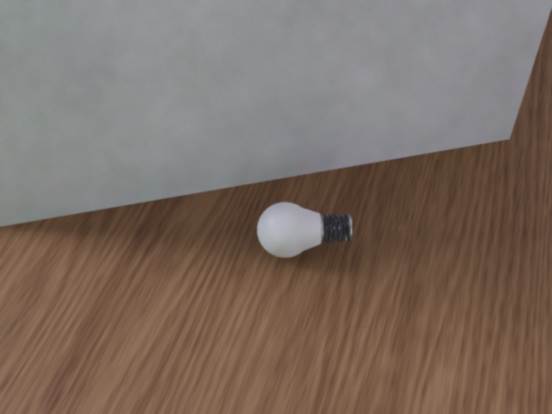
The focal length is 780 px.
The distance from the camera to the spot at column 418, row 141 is 34 centimeters.
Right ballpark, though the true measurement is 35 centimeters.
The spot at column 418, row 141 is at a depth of 35 centimeters.
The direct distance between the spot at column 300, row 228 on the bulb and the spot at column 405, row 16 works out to 9 centimeters.
